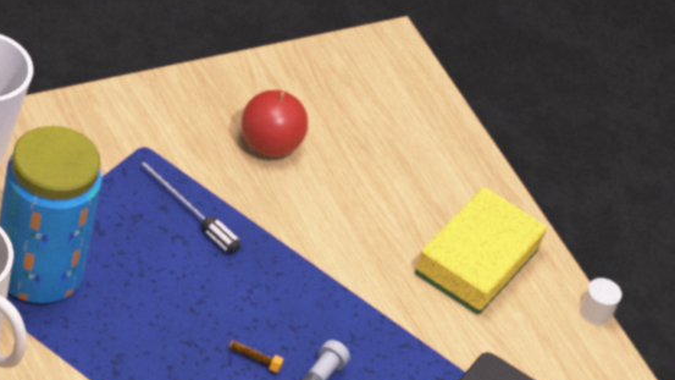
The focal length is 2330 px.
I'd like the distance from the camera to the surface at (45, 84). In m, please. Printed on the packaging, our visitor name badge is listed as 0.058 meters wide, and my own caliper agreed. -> 3.26 meters
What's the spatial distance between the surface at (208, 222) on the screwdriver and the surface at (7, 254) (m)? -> 0.24 meters
